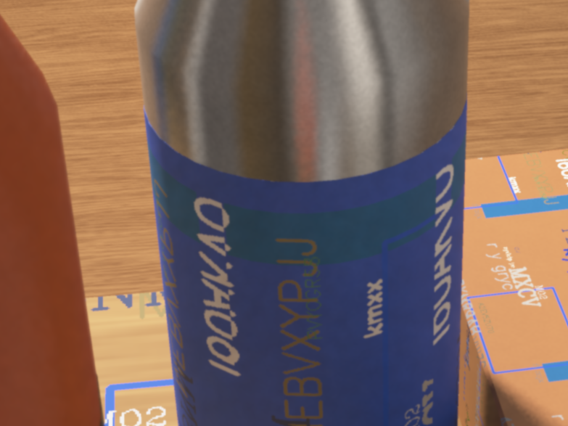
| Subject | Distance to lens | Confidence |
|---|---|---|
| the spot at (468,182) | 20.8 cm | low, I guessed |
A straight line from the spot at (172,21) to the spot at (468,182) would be 14.5 cm long.
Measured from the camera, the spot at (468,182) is 40.5 cm away.
